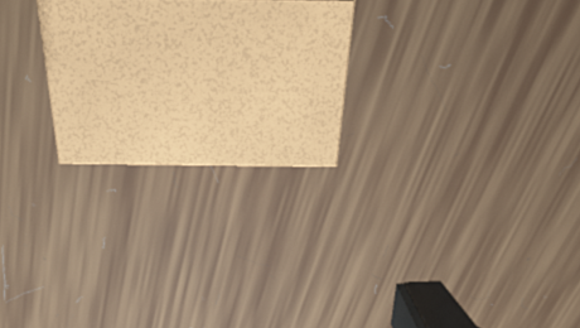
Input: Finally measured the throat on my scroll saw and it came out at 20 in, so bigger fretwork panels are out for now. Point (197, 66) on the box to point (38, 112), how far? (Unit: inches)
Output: Roughly 5 in
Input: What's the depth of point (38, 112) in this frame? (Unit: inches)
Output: Roughly 9 in
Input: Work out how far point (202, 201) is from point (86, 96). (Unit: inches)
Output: Roughly 5 in
